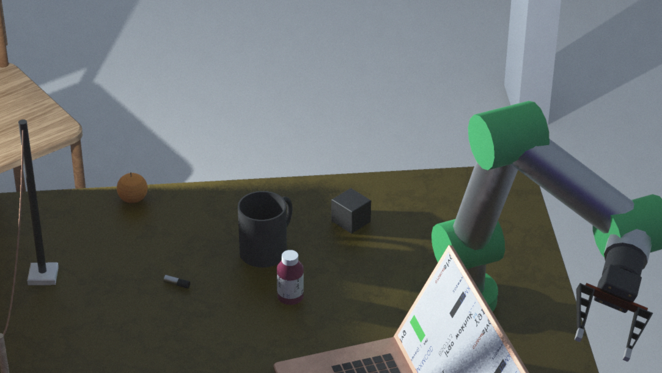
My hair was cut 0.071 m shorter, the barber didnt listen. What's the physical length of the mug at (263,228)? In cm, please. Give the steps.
Depth ≈ 322.7 cm
Edges: (264, 191), (264, 267)
Apparent span = 267 - 191 = 76 px
Focal length ≈ 1690 px
Actual span = depth * apparent span / focal length = 322.7 * 76 / 1690 = 14.5 cm
